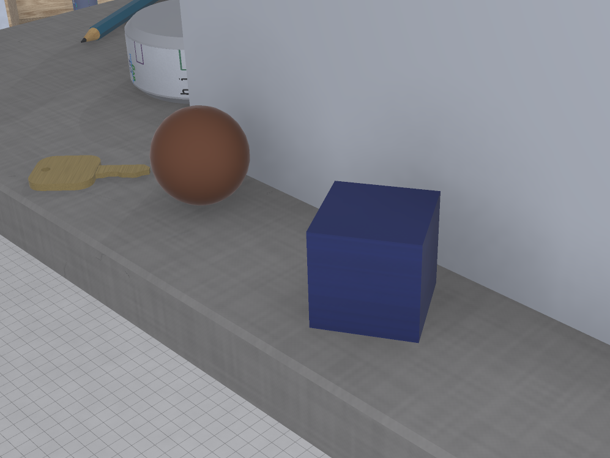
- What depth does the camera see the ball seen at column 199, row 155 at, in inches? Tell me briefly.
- About 13.6 inches from the camera.
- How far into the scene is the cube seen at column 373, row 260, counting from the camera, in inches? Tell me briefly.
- Roughly 10.8 inches from the viewpoint.
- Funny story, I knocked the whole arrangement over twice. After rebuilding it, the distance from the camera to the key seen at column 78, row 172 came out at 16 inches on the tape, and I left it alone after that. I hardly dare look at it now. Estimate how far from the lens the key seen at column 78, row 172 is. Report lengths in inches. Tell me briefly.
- It's 16 inches away.
